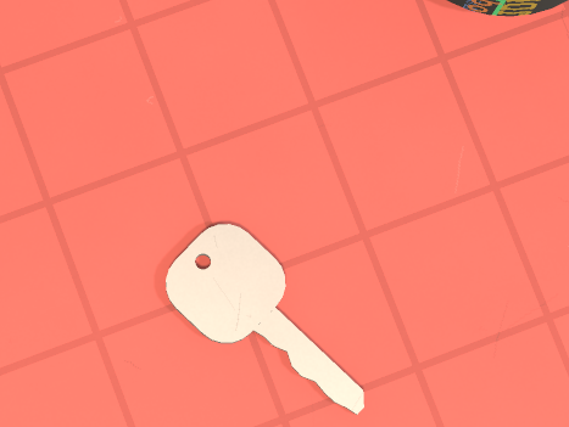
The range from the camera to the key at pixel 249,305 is 49 centimeters.
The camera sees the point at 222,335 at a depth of 49 centimeters.
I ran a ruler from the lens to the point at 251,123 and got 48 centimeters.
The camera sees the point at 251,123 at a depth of 48 centimeters.
